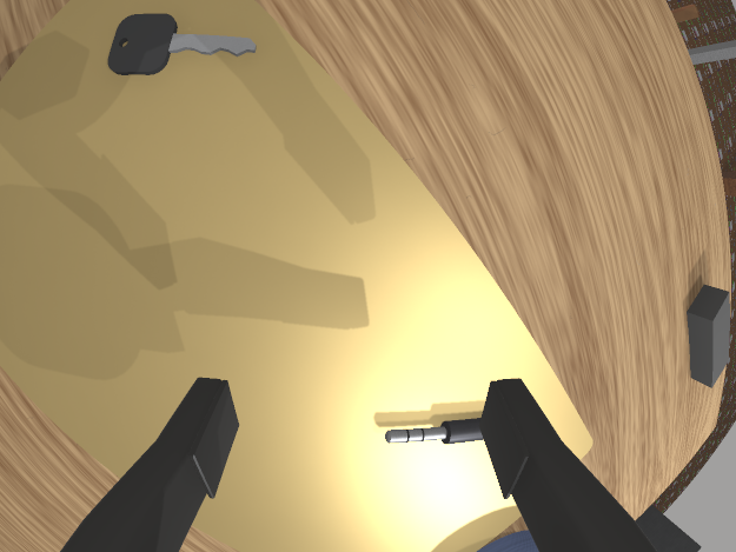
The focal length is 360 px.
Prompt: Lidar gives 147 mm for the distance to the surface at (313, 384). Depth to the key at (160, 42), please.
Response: 102 mm

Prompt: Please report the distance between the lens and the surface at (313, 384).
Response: 147 mm

